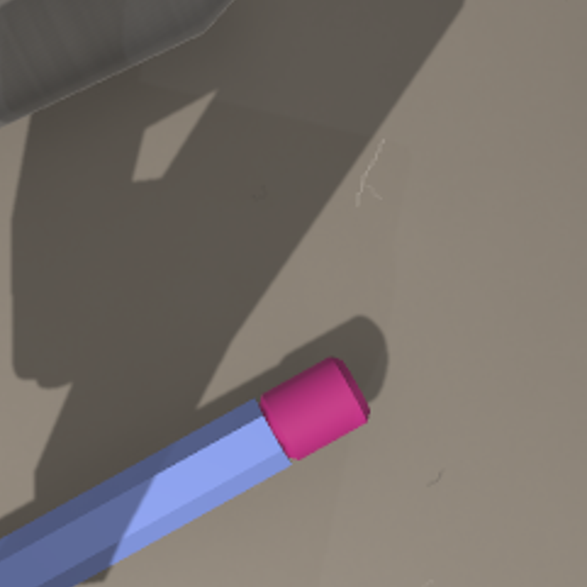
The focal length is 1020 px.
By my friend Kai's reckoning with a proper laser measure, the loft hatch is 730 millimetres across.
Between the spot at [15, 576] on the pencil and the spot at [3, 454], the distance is 16 millimetres.
